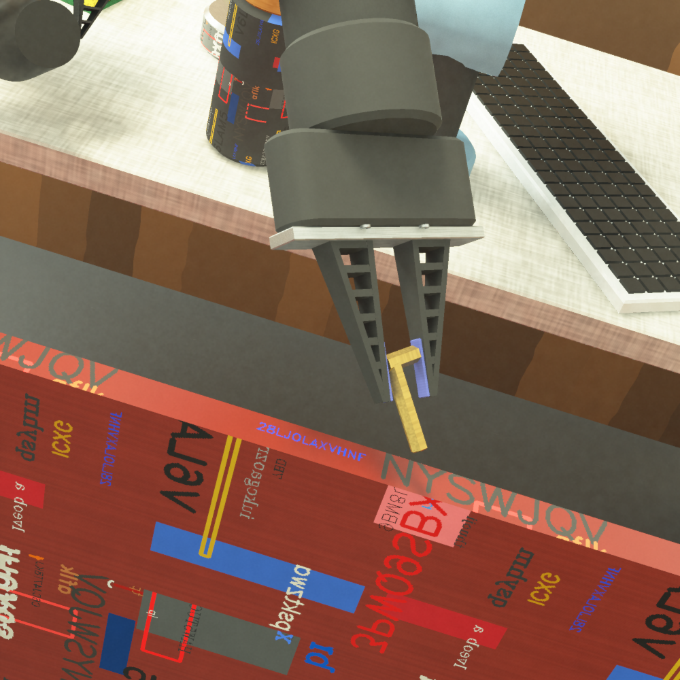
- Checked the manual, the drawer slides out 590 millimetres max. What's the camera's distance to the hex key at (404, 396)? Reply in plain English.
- 494 millimetres from the camera.
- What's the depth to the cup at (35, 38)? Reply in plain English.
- About 768 millimetres.
